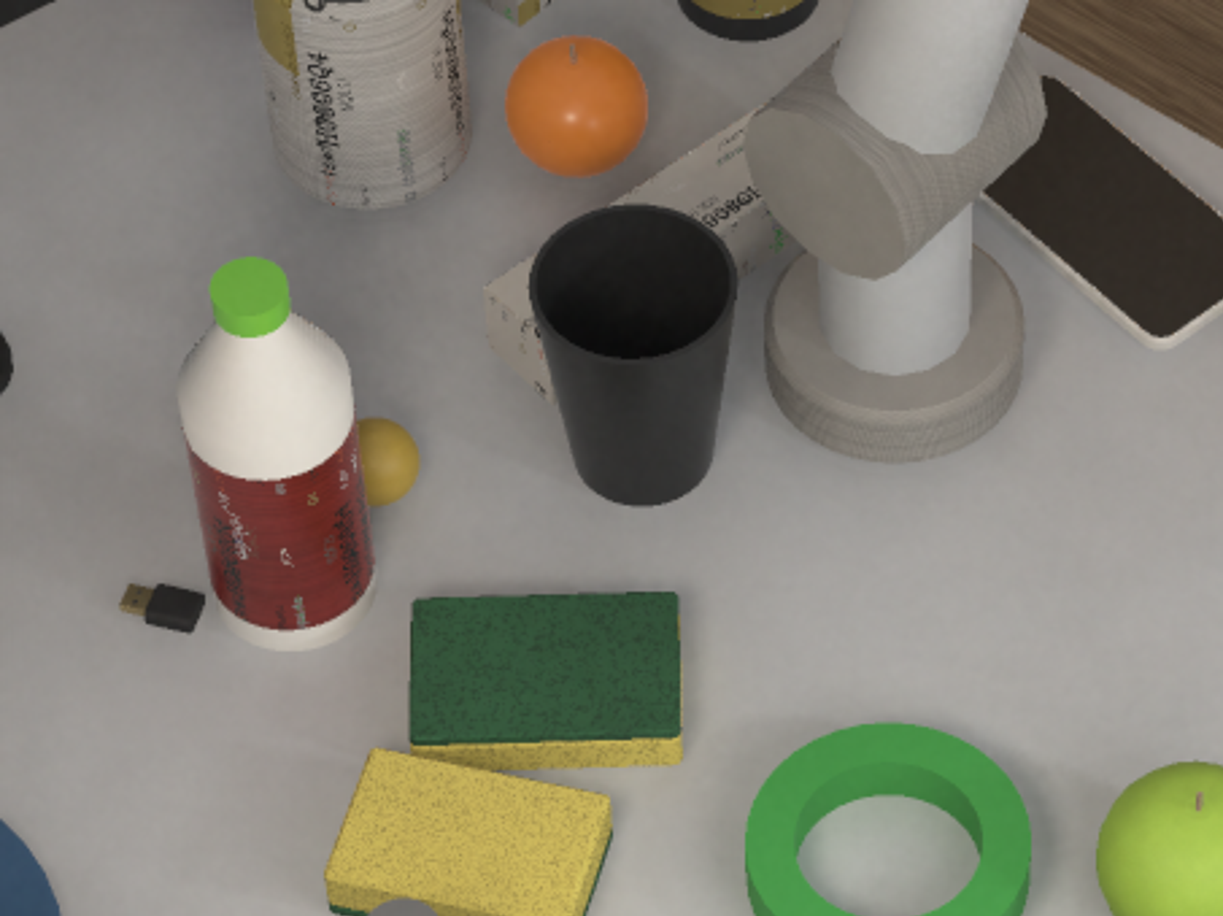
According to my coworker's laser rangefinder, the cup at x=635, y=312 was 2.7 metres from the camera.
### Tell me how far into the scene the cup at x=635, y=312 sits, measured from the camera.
Based on your figure, 2.7 metres.

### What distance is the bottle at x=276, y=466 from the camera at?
It's 2.52 metres away.

